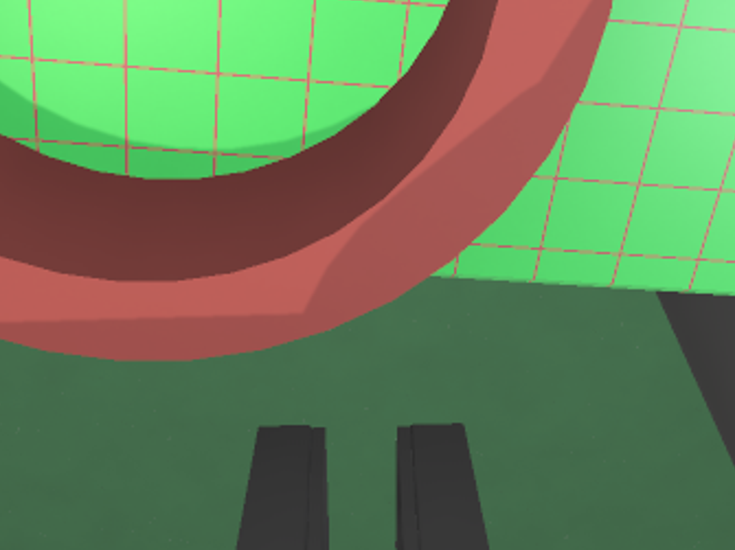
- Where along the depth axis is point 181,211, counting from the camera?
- Around 138 mm.
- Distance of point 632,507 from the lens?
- Around 1210 mm.
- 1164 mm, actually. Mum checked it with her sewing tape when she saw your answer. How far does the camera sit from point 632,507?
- 1164 mm.
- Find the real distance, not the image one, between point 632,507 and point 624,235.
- Around 1075 mm.
